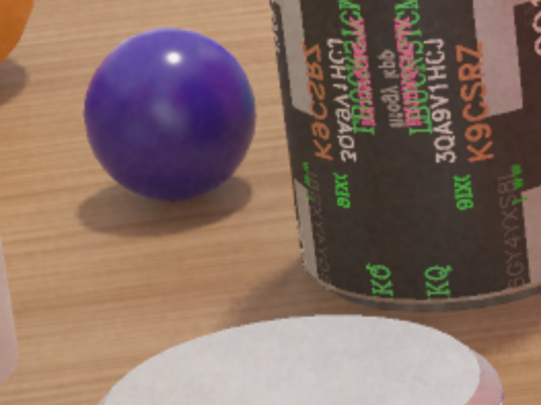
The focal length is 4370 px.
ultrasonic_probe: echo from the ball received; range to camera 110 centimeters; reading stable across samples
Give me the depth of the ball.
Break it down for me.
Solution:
Depth ≈ 110.0 cm, as given
Answer: 110.0 cm
